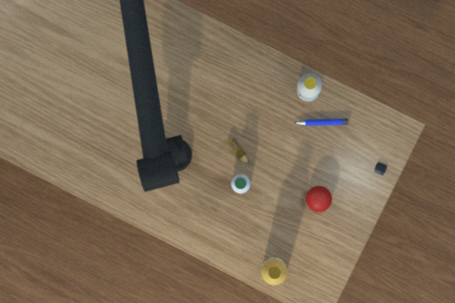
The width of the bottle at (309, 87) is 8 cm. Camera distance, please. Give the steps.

Physical size ≈ 8.0 cm (given)
Edge pixels: (298, 83), (319, 90)
Size in pixels = √((319 − 298)² + (90 − 83)²) = 22 px
Focal length ≈ 1190 px
Depth = focal length × physical size ÷ size in pixels = 1190 × 8.0 ÷ 22 = 432.7 cm
